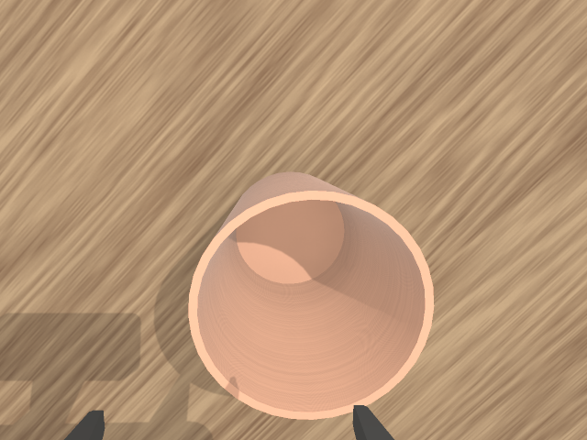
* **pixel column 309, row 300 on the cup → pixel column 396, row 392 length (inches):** 3.3
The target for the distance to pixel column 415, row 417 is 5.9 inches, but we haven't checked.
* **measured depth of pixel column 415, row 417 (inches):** 13.6
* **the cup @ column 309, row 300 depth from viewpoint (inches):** 11.8
